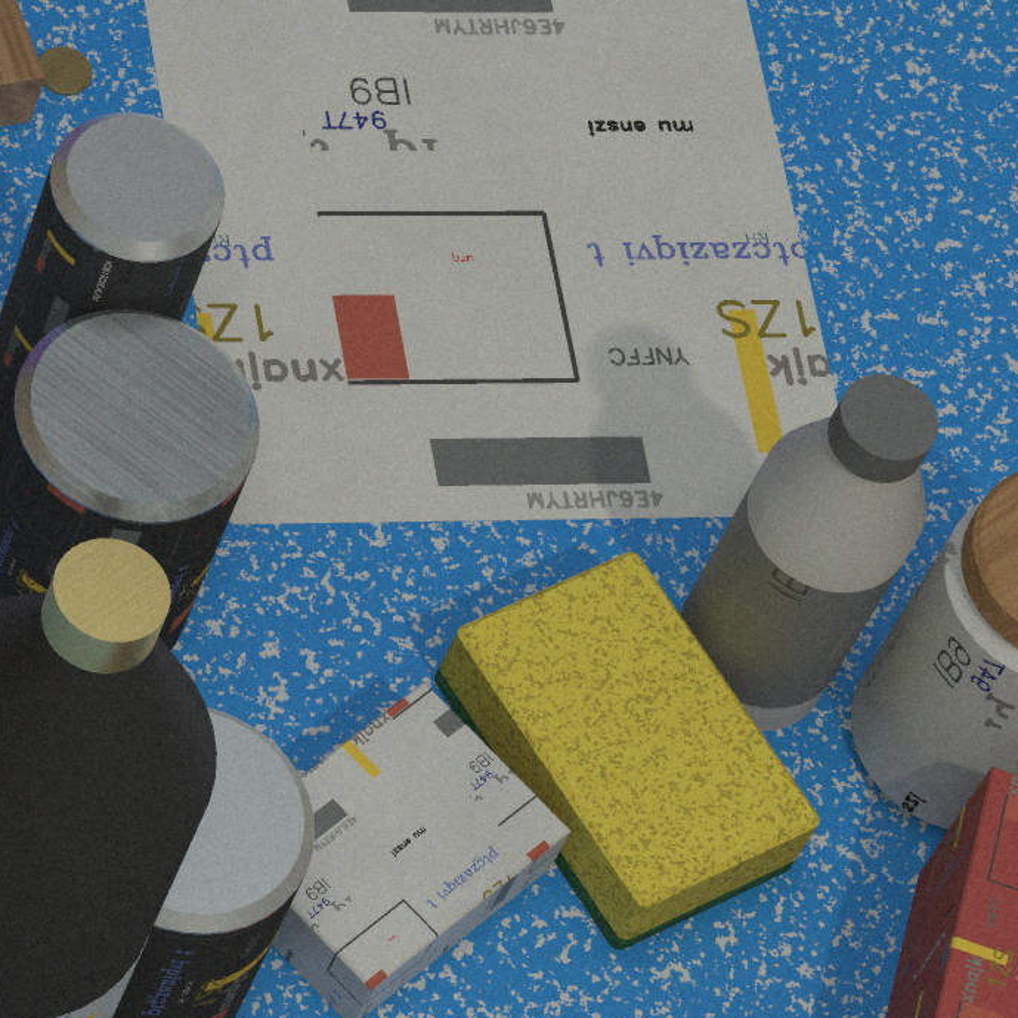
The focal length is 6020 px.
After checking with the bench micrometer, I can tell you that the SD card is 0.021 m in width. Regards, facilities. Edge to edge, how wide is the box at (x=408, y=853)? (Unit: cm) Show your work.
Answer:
Depth ≈ 182.1 cm
Endpoints: (272, 944), (502, 761)
Span in the image = √((502 - 272)² + (944 - 761)²) = 294 px
Actual span = depth × span in the image / focal length = 182.1 × 294 / 6020 = 8.9 cm
